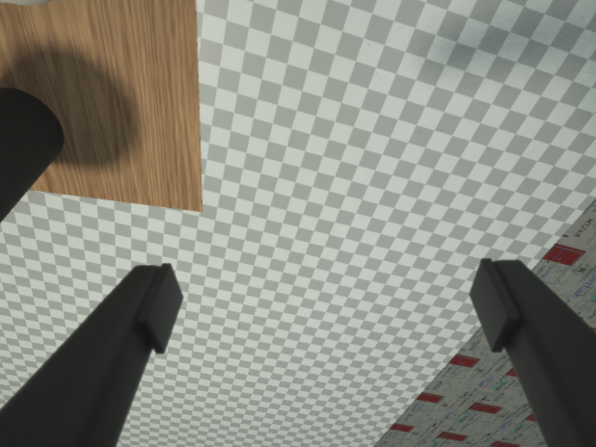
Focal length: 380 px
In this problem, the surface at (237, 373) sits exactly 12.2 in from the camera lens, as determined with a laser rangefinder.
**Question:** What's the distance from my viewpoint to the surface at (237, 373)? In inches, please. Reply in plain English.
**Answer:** 12.2 in.

